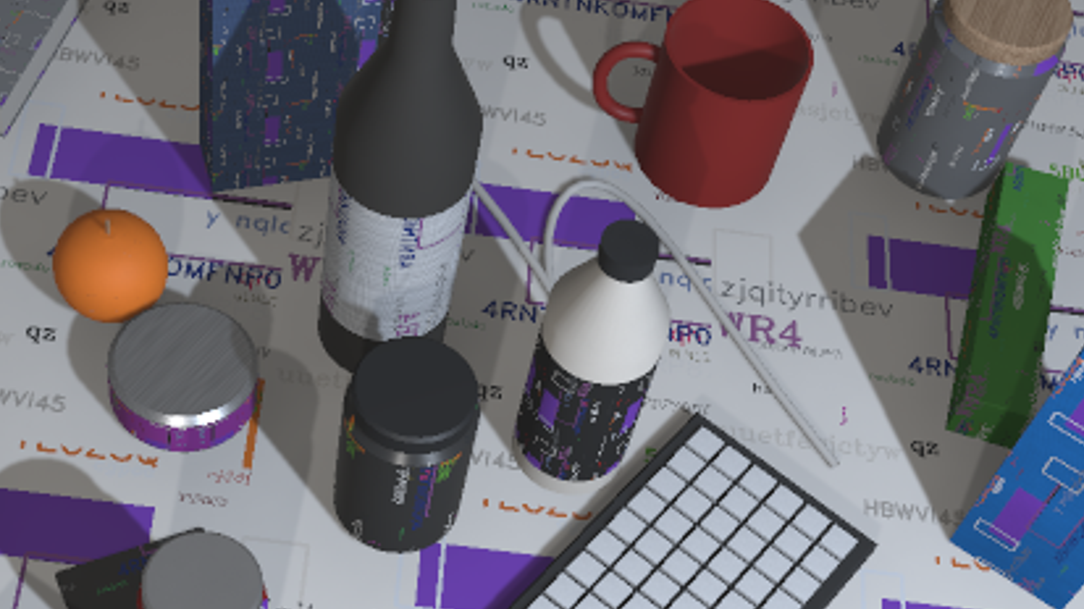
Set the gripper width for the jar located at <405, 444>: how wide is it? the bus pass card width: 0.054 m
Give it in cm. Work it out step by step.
Depth ≈ 97.6 cm
Opposite edges: (342, 430), (467, 458)
Size in the image = √((467 - 342)² + (458 - 430)²) = 128 px
Focal length ≈ 1890 px
True size = depth · size in the image / focal length = 97.6 · 128 / 1890 = 6.6 cm
